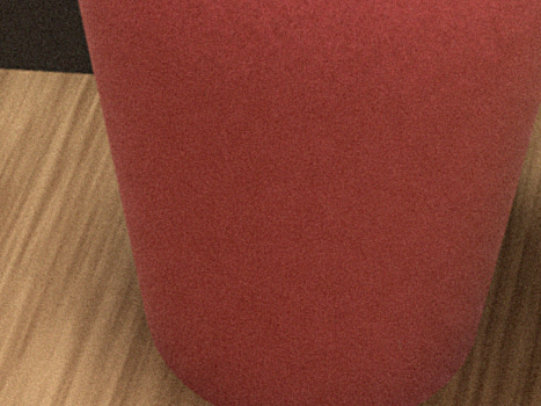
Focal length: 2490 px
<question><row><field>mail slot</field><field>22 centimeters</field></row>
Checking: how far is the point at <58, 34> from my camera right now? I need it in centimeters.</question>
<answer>39.9</answer>
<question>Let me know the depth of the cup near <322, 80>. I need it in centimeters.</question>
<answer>29.4</answer>
